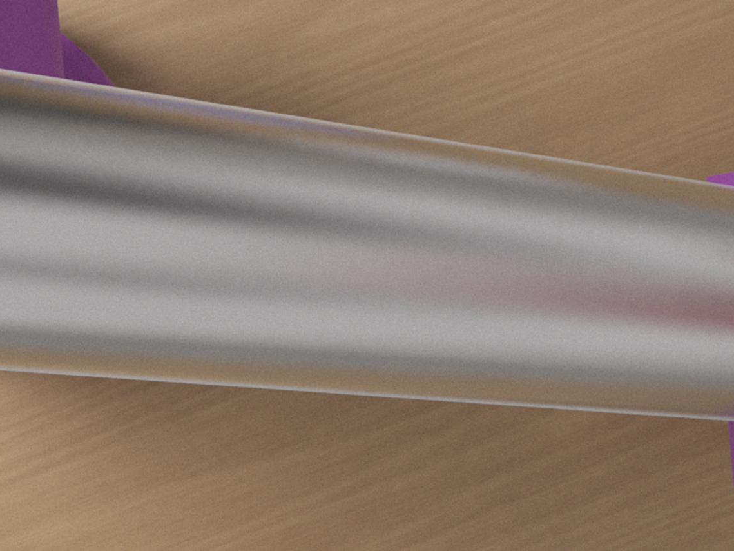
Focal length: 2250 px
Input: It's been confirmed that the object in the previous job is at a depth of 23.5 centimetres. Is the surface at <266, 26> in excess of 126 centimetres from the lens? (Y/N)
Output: N.
